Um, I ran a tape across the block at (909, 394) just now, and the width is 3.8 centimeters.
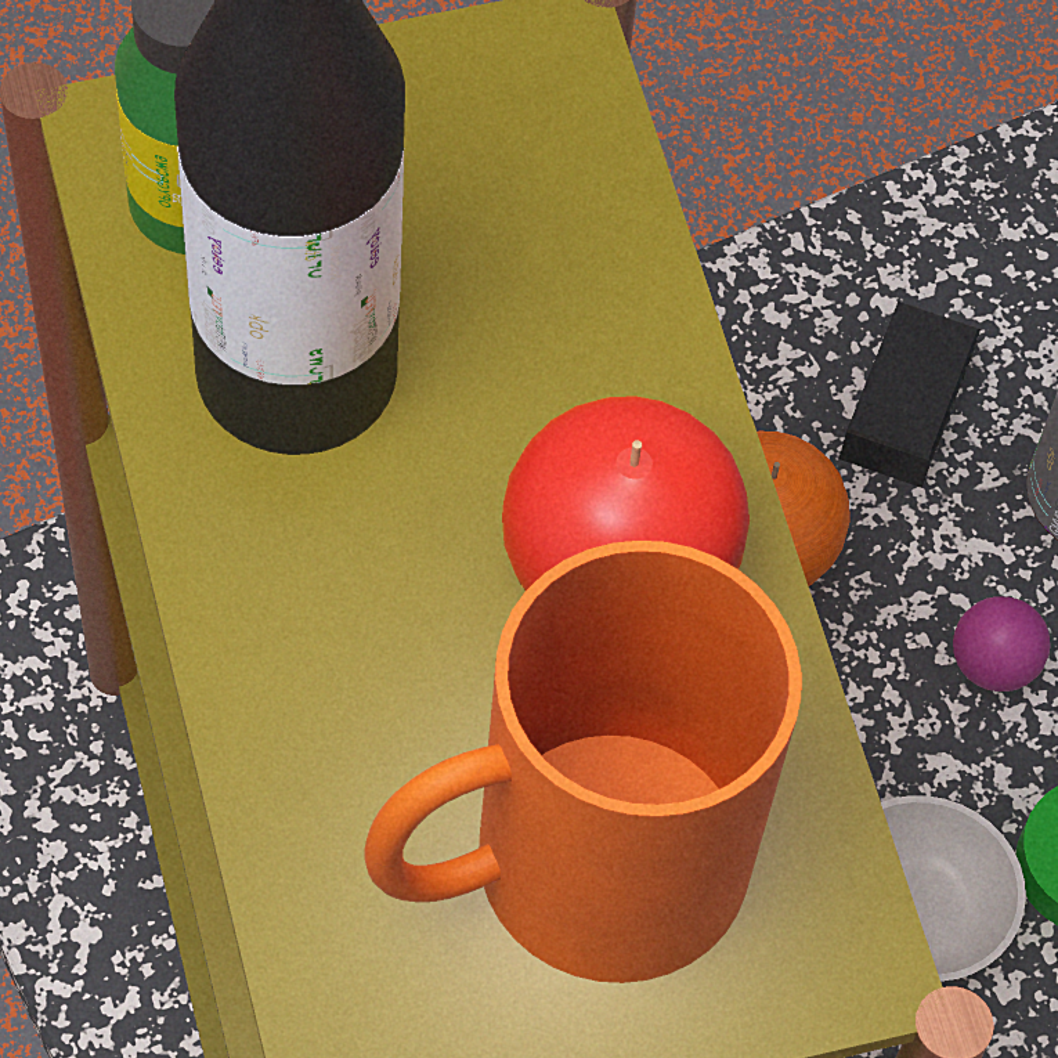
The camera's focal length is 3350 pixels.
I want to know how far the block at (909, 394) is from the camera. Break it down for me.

True span = 3.8 cm (from the question)
Endpoints: (867, 377), (951, 409)
Span in the image = sqrt((951 - 867)^2 + (409 - 377)^2) = 90 px
Depth = focal length * true span / span in the image = 3350 * 3.8 / 90 = 141.4 cm
